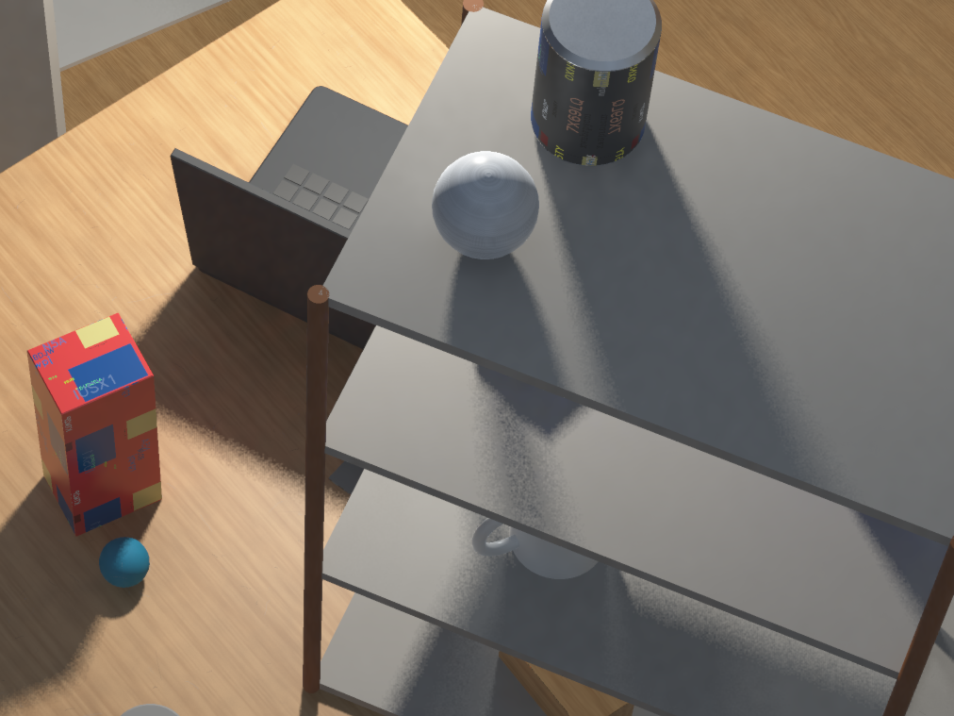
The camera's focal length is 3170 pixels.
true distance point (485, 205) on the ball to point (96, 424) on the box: 0.55 m
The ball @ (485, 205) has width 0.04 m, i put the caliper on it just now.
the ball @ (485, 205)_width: 0.04 m
